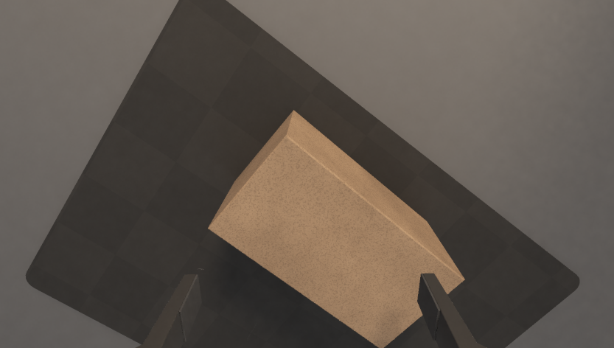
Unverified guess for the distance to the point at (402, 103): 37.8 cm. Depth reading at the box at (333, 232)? 19.3 cm
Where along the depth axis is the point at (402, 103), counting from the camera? 24.3 cm
